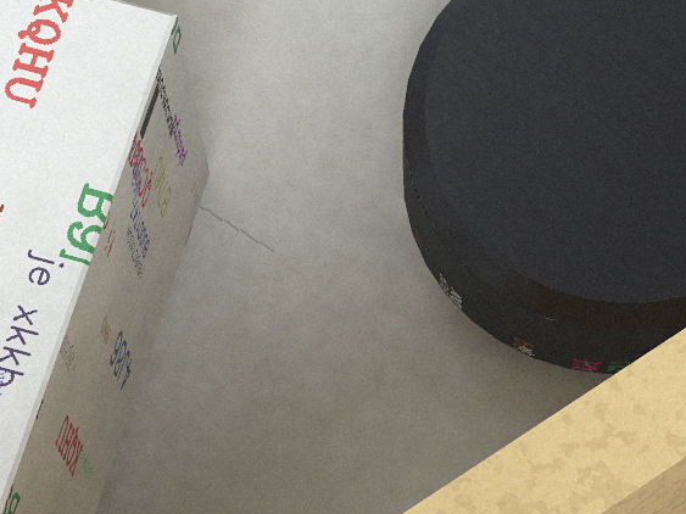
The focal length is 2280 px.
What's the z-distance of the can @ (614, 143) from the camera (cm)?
about 43.5 cm
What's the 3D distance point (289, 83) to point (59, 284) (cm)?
about 10.9 cm
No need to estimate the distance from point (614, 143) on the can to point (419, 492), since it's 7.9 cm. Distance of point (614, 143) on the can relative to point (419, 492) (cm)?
7.9 cm
